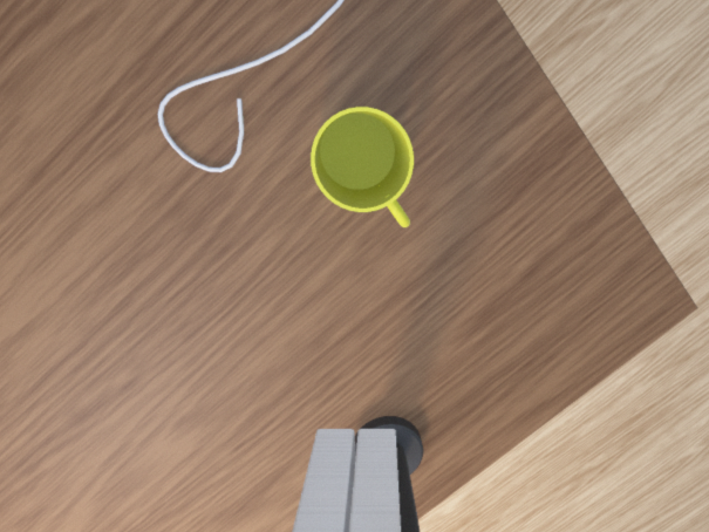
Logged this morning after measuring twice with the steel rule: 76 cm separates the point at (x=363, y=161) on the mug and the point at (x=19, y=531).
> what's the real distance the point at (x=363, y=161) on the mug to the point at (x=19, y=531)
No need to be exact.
76 cm
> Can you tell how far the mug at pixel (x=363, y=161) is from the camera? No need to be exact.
approximately 58 cm
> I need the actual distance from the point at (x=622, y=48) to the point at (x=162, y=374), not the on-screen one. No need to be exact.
approximately 157 cm
